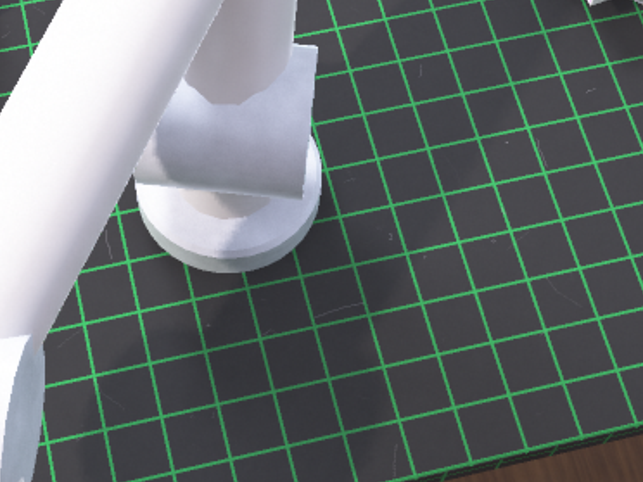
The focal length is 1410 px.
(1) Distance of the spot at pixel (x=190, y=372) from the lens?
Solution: About 38.3 inches.
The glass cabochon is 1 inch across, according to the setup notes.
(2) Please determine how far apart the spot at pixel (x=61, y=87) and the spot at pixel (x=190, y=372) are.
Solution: Just about 11.9 inches.
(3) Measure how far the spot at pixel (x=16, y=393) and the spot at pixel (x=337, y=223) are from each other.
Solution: It comes to 14.8 inches.
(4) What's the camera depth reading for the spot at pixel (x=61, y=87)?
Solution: Estimated at 28.6 inches.
